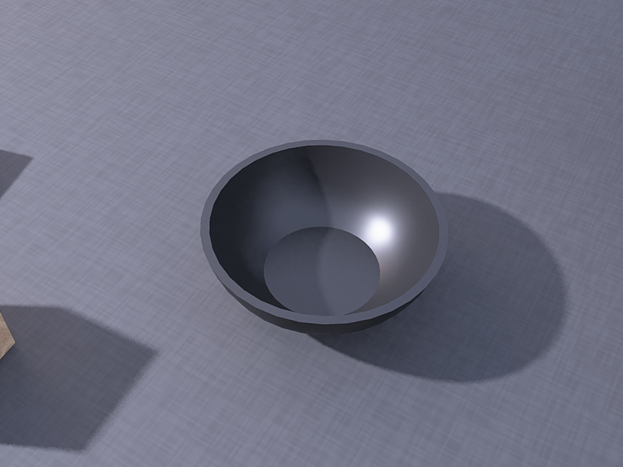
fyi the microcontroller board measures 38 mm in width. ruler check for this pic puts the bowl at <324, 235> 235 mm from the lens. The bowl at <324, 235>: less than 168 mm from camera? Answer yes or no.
no

